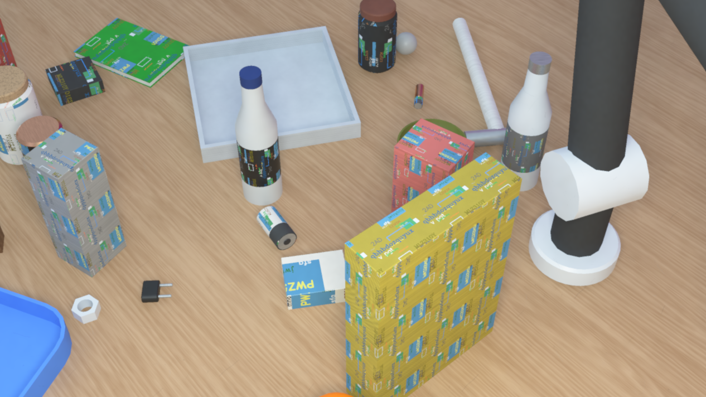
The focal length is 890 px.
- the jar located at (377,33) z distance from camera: 148.4cm.
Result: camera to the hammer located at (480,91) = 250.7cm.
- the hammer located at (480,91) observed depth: 250.7cm.
